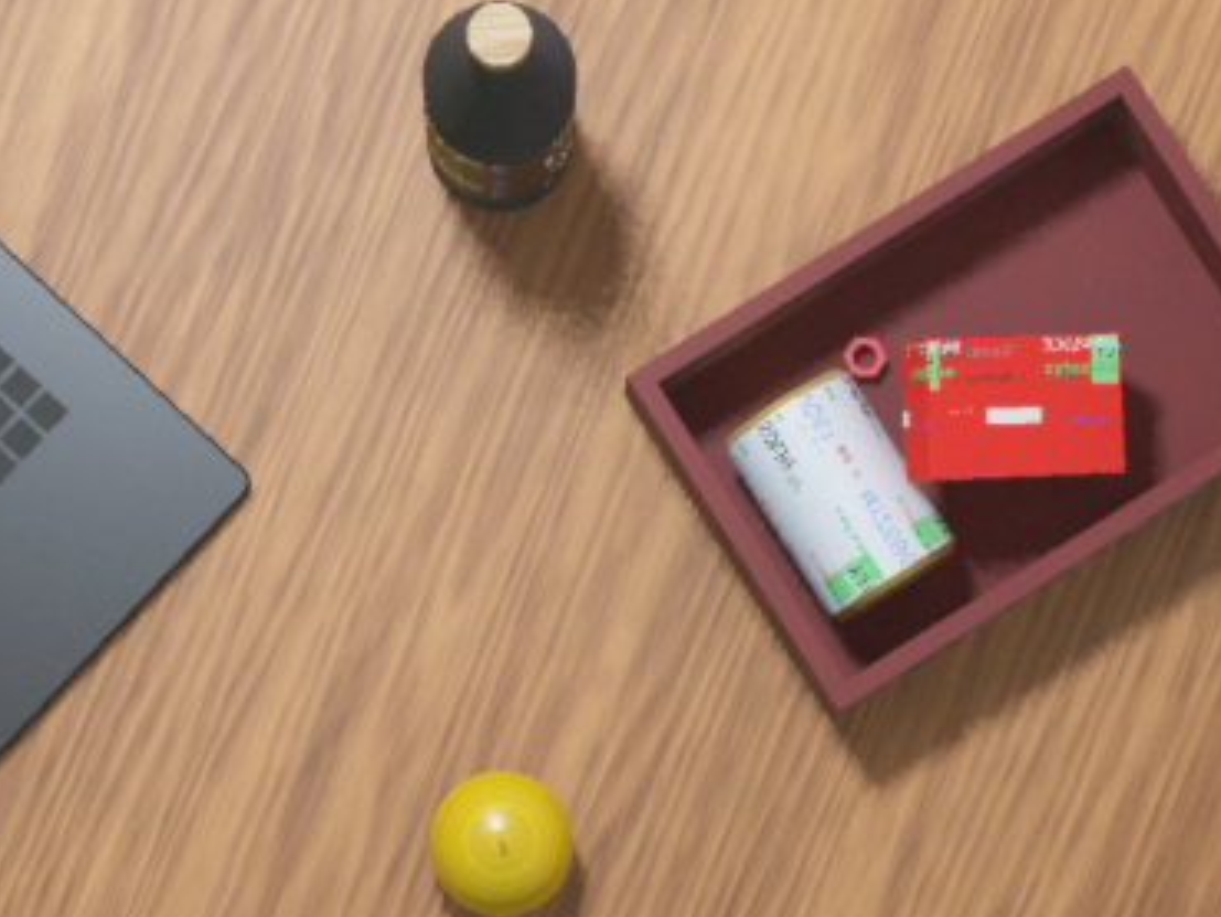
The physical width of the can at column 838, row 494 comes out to 0.07 m.
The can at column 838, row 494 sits 3.19 m from the camera.
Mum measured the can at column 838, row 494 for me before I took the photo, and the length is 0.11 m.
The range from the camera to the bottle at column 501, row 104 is 3.06 m.
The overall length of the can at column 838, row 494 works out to 0.11 m.
